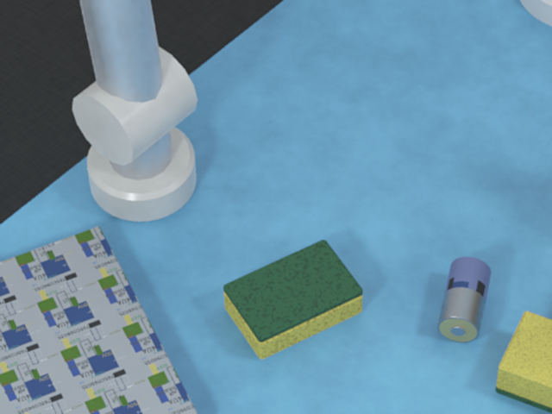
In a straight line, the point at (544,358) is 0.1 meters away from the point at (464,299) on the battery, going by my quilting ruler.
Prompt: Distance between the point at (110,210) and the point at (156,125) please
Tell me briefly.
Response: Straight line: 0.13 meters.

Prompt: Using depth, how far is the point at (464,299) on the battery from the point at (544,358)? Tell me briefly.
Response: That's given as 0.1 meters.

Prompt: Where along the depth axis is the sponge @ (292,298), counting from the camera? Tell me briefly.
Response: The depth is 1.77 meters.

